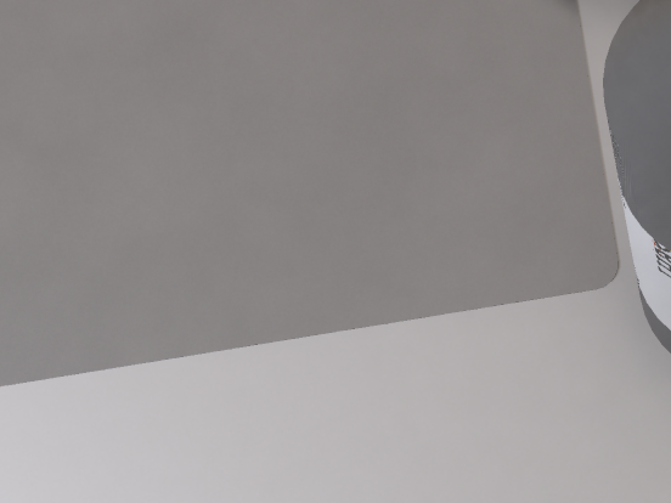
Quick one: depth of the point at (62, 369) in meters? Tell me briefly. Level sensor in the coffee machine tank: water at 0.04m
1.4m, roughly.
